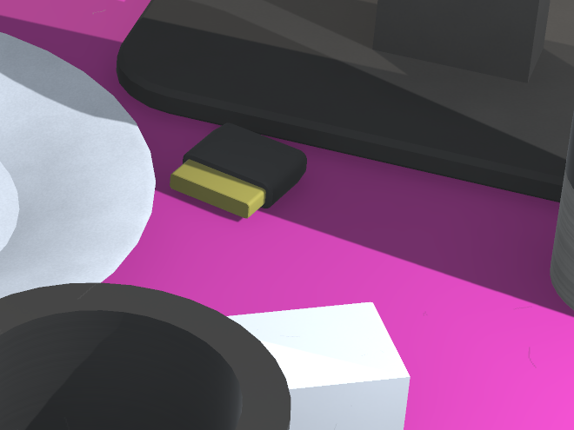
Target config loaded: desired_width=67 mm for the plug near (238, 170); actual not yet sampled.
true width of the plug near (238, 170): 35 mm
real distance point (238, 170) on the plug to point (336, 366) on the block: 122 mm
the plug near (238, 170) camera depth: 1007 mm
